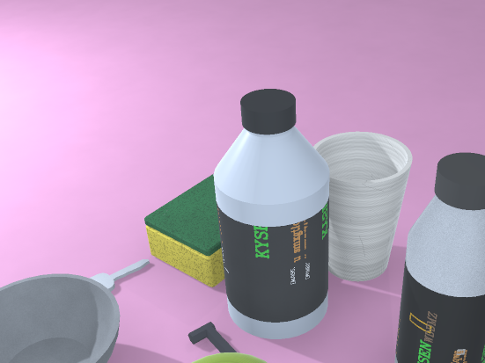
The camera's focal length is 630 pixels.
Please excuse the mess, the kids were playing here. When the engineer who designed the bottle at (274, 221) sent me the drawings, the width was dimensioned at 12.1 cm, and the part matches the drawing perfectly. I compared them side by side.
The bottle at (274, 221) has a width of 12.1 cm.
